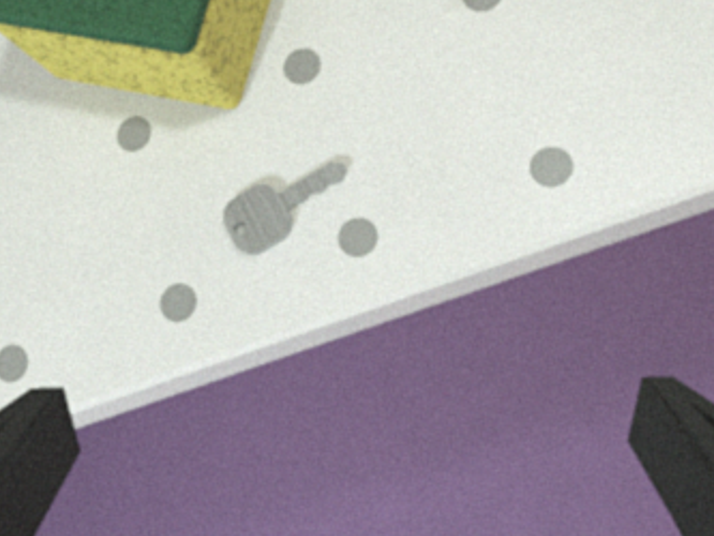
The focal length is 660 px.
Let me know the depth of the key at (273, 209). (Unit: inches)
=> 7.9 inches.
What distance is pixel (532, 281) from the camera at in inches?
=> 35.8 inches.
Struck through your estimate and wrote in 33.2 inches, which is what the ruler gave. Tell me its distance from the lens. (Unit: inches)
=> 33.2 inches.
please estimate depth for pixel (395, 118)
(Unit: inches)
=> 7.4 inches.
